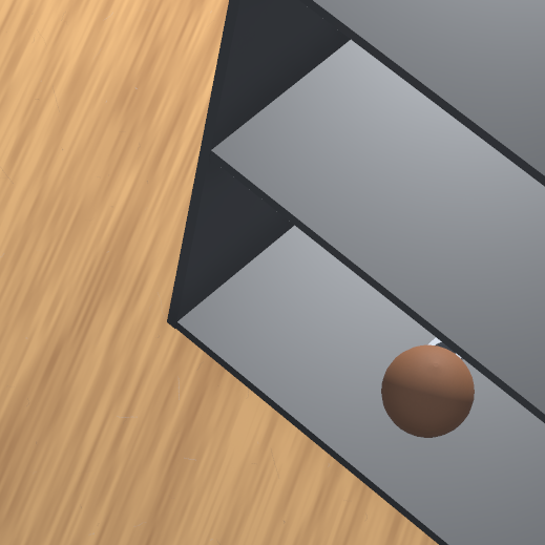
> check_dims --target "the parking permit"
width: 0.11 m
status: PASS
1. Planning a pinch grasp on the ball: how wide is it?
roughly 0.04 m
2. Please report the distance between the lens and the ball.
roughly 1.56 m
